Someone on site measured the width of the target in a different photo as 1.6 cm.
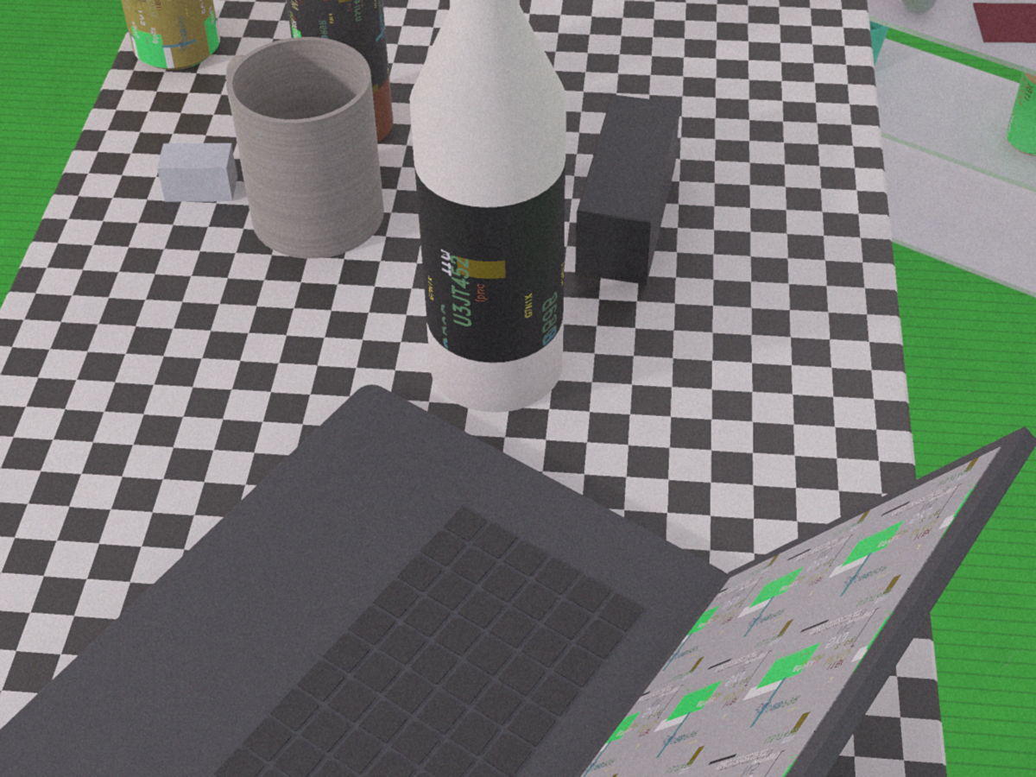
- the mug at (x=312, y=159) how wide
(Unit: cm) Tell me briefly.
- About 8.1 centimetres.
